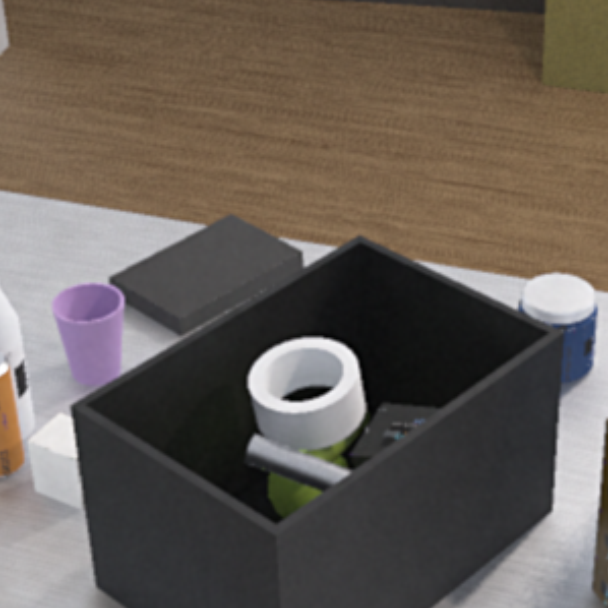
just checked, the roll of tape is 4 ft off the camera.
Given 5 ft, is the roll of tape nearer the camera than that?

yes

